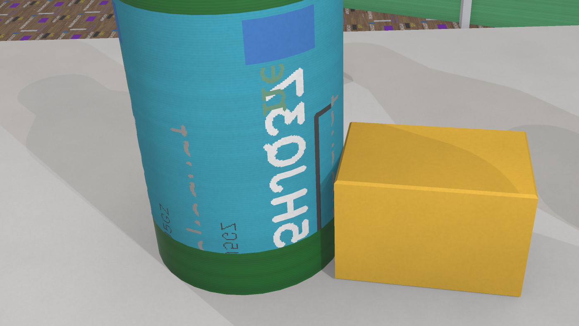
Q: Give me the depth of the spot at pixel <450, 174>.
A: 17.7 centimetres
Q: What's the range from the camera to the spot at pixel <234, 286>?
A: 19 centimetres
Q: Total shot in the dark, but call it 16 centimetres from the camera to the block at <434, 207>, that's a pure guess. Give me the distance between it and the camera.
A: 17.5 centimetres
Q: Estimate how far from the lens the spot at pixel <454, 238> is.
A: 17.9 centimetres
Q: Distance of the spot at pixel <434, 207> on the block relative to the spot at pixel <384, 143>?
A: 2.6 centimetres
